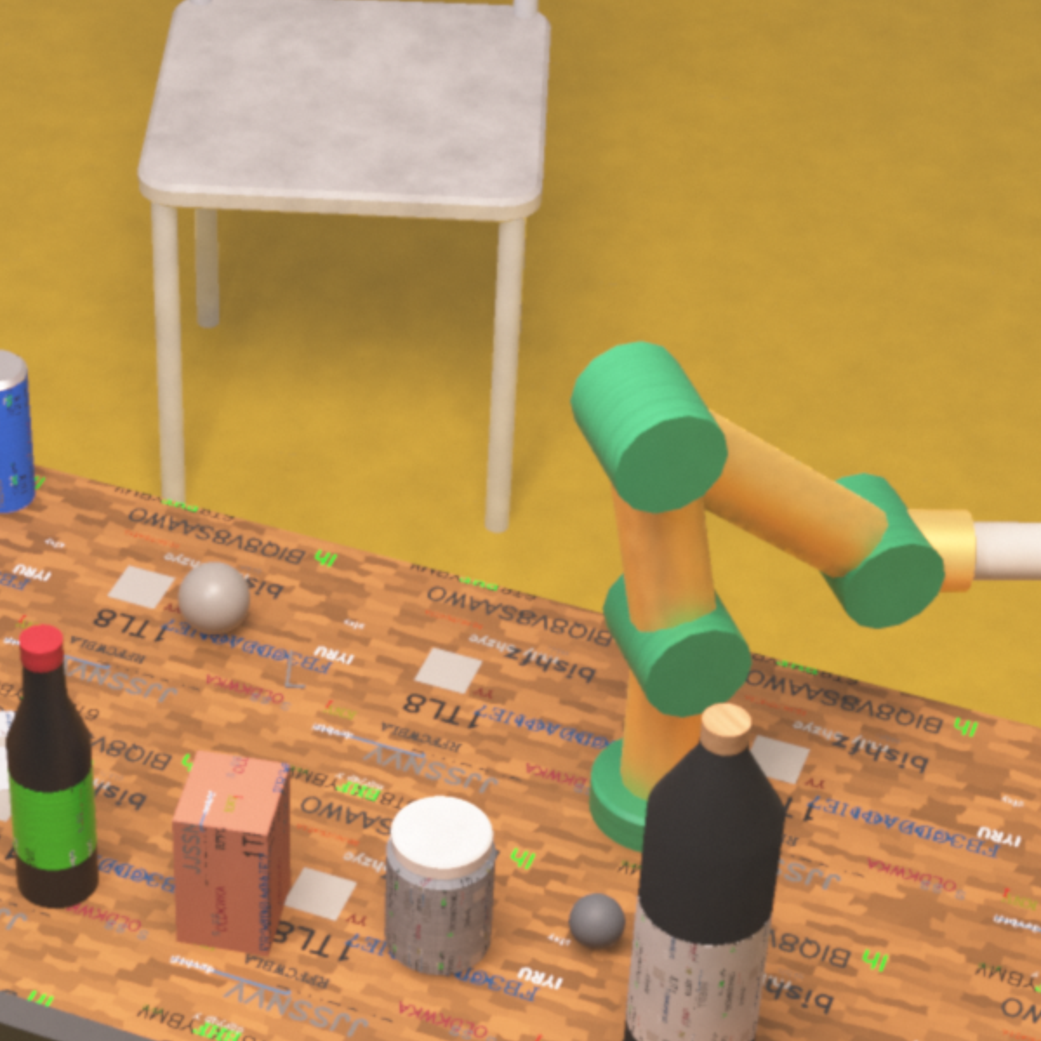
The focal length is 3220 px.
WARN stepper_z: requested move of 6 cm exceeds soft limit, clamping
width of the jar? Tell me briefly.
Roughly 7 cm.
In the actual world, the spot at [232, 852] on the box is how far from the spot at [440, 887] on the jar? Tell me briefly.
About 15 cm apart.
